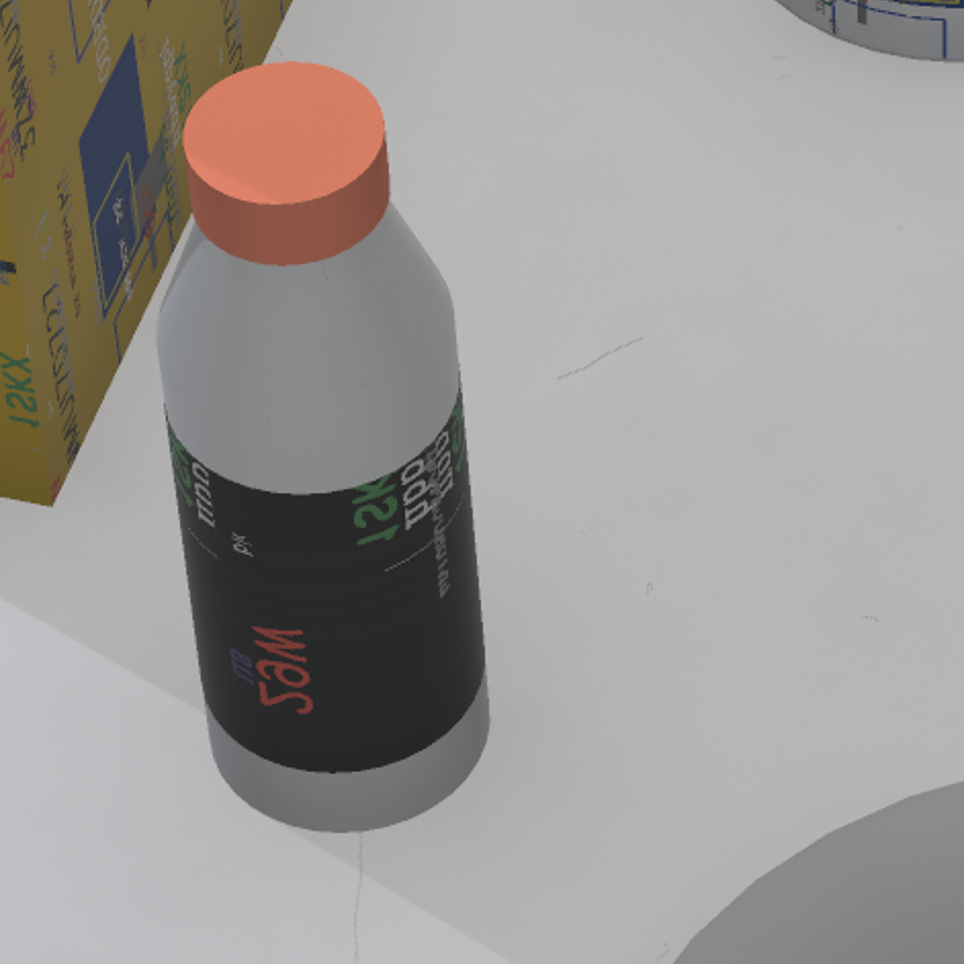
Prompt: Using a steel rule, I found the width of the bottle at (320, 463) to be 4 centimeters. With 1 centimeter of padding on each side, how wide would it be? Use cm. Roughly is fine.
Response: 6

